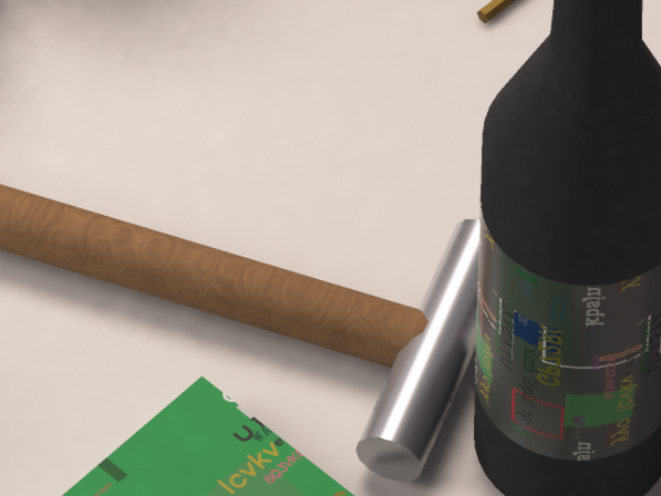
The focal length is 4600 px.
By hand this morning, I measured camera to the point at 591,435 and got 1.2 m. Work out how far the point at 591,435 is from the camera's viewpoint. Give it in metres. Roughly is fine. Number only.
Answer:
1.2
